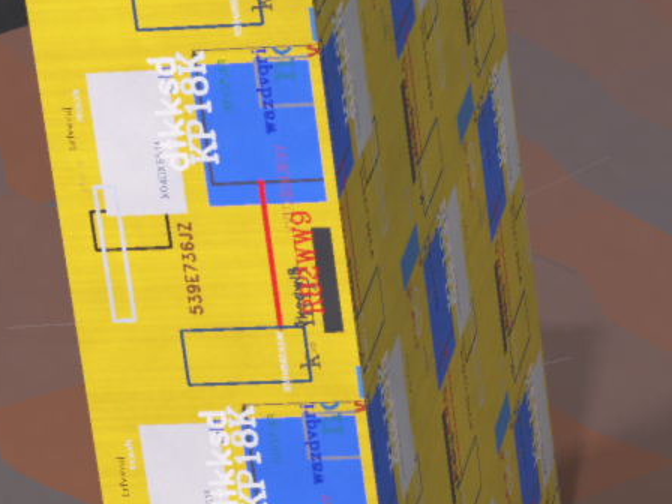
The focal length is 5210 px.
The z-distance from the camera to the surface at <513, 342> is 125 cm.
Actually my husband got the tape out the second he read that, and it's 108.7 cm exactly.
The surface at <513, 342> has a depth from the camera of 108.7 cm.
